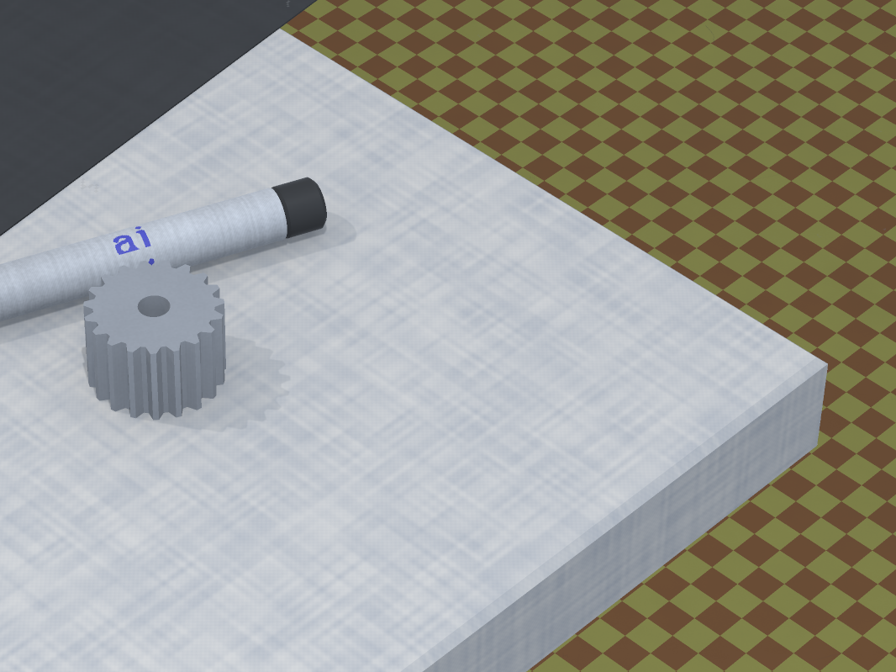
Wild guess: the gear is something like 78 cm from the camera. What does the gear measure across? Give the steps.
Depth ~ 75.2 cm
Opposite edges: (86, 343), (224, 336)
Size in the image = sqrt((224 - 86)**2 + (343 - 336)**2) = 138 px
Focal length ~ 3440 px
True size = depth * size in the image / focal length = 75.2 * 138 / 3440 = 3.0 cm
